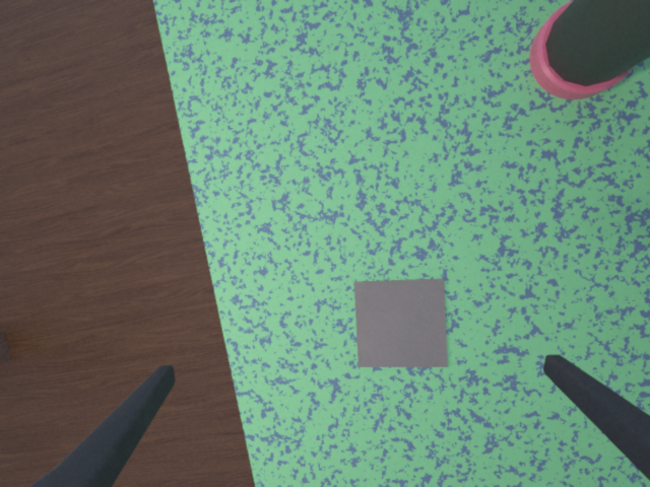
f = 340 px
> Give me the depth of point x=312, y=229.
15.1 inches.
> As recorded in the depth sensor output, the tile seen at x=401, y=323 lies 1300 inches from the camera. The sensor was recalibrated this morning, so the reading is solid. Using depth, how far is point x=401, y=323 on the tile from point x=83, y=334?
56.5 inches.
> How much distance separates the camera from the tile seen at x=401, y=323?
1300 inches can't be right. It looks like about 14.7 inches.
